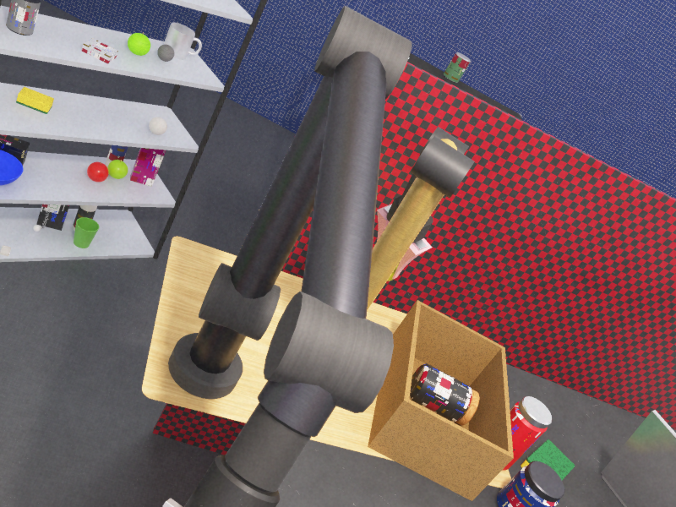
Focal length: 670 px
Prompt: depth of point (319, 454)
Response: approx. 103.6 centimeters

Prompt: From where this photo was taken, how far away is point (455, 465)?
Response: approx. 108.2 centimeters

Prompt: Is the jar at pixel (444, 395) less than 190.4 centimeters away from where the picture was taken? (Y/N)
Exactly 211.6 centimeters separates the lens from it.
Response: N

